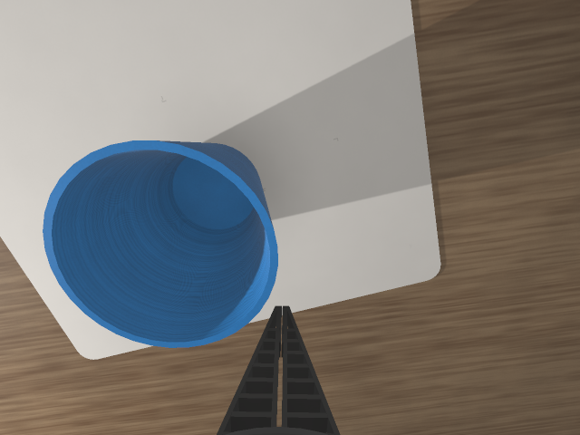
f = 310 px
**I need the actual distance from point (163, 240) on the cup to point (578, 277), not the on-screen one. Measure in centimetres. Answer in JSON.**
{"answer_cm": 29.8}

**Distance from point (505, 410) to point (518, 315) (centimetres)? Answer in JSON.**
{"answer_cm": 10.6}

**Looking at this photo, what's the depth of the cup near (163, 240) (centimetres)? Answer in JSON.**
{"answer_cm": 17.5}

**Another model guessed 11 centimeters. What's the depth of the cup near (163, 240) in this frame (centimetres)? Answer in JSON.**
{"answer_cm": 17.5}

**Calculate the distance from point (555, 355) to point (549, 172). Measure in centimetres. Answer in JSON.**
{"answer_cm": 16.5}

